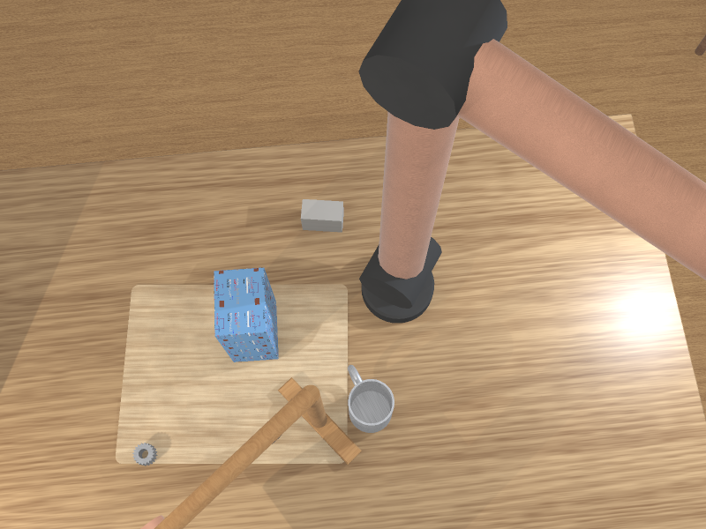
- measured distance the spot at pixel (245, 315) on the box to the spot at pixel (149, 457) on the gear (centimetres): 28.8
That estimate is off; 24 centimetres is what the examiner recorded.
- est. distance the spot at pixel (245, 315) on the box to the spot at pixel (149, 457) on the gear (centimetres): 24
